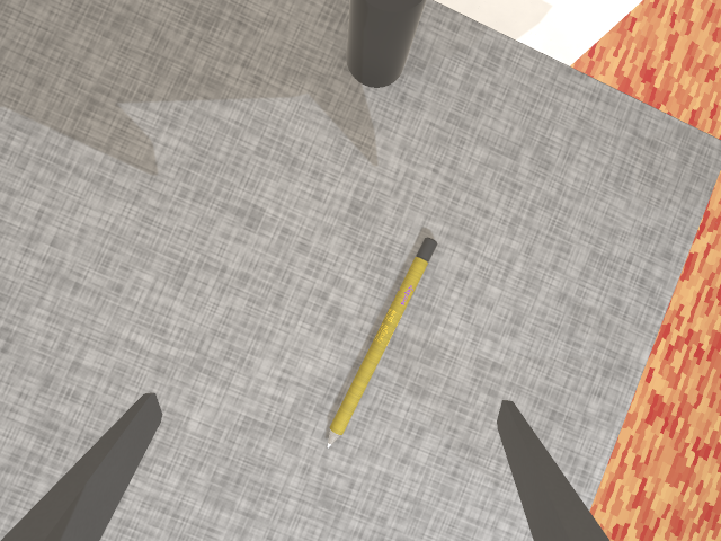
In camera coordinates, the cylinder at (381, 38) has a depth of 191 millimetres.
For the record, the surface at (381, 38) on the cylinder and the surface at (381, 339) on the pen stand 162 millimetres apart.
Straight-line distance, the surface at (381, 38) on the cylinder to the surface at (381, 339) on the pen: 162 millimetres.
